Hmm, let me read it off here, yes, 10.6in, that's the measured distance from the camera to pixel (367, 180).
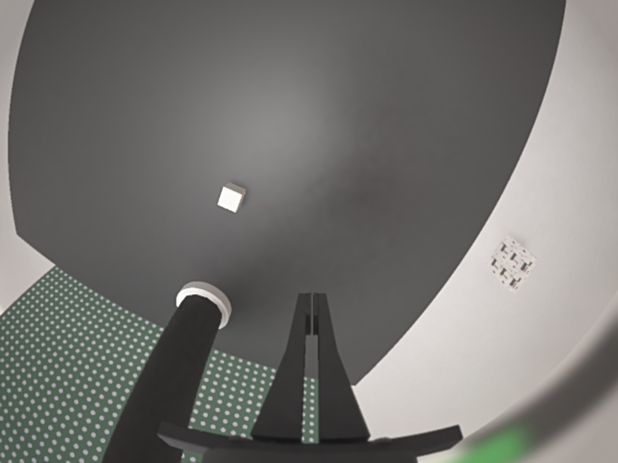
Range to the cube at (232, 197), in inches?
That's 10.2in.
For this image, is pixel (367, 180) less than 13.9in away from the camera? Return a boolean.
true
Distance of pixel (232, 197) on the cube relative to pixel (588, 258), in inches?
Straight line: 105.4in.
